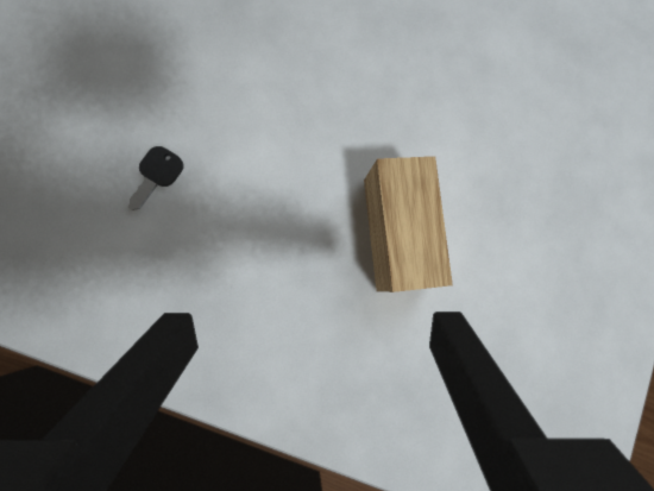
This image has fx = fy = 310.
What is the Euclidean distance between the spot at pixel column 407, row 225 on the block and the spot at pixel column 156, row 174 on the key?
Approximately 6 inches.
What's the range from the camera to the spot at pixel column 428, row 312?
Approximately 8 inches.
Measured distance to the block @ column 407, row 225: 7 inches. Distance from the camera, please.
7 inches.
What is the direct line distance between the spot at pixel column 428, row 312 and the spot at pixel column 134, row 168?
Approximately 8 inches.
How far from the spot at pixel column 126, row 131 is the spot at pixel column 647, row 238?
Approximately 15 inches.
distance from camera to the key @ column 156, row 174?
Approximately 8 inches.
